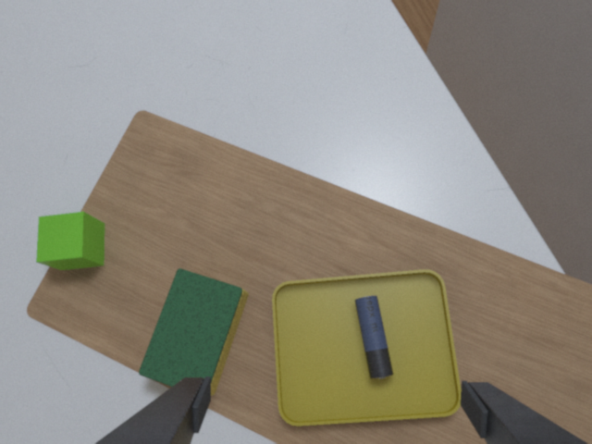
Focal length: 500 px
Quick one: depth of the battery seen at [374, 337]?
about 436 mm
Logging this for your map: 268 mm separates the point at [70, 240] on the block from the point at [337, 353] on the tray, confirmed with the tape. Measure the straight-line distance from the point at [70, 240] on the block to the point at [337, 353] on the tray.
268 mm
